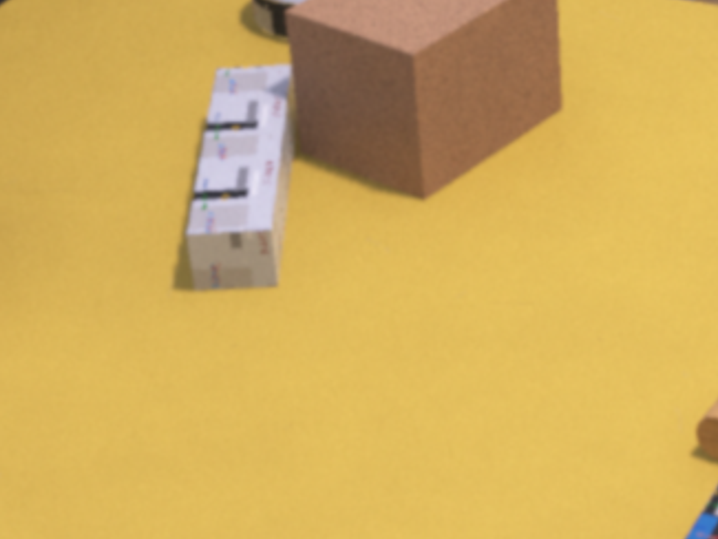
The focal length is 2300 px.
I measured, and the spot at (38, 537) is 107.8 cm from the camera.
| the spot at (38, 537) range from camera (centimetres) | 107.8 |
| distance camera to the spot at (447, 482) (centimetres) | 108.6 |
